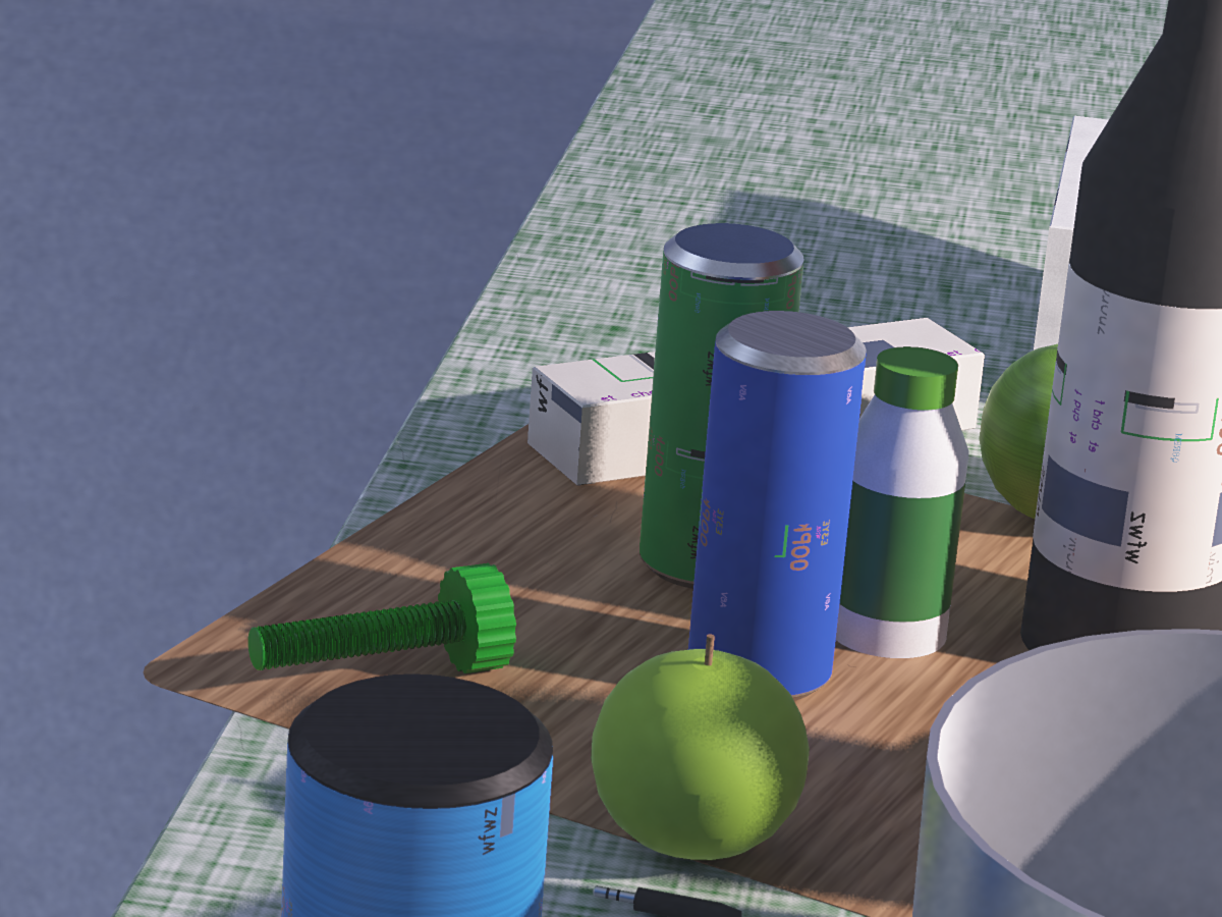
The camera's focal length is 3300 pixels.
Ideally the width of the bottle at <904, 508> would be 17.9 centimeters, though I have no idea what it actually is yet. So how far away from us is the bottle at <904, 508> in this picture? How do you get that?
Physical size ≈ 4.1 cm
Edge pixels: (851, 497), (962, 508)
Size in the image = √((962 - 851)² + (508 - 497)²) = 112 px
Distance from the camera = focal length × physical size / size in the image = 3300 × 4.1 / 112 = 120.8 cm
